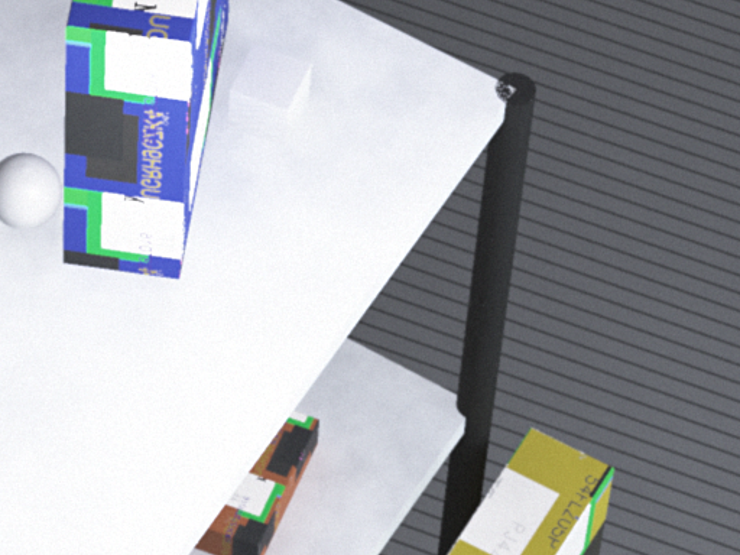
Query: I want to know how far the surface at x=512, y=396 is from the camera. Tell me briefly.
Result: 11.7ft or so.
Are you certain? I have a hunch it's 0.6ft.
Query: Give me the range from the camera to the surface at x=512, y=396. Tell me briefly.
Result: I'd estimate 11.7ft.
